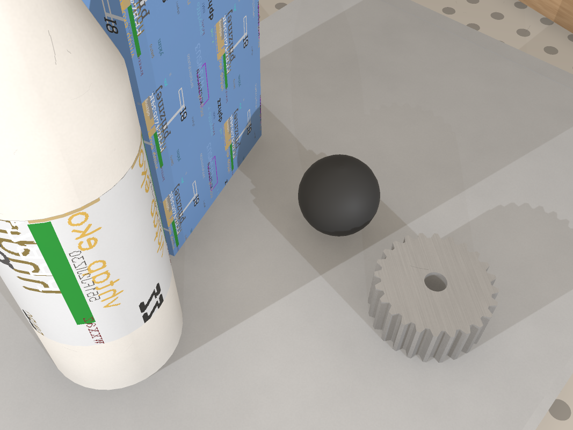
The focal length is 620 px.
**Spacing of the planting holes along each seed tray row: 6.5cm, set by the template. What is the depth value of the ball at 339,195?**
The ball at 339,195 sits about 28.5cm away.

